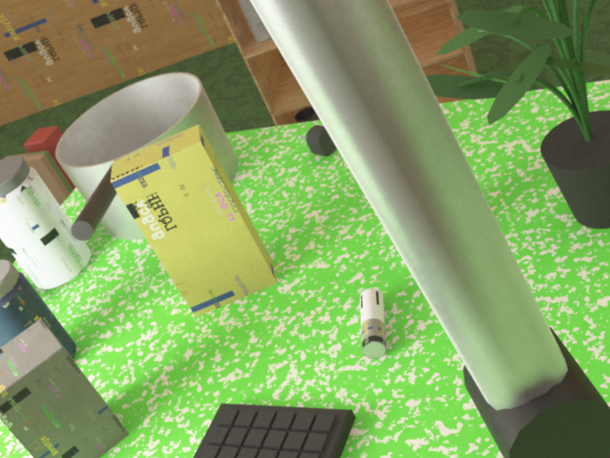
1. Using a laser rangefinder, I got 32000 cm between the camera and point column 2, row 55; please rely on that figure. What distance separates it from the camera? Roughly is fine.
32000 cm can't be right. It looks like about 342 cm.
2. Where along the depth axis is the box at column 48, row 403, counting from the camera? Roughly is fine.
77 cm
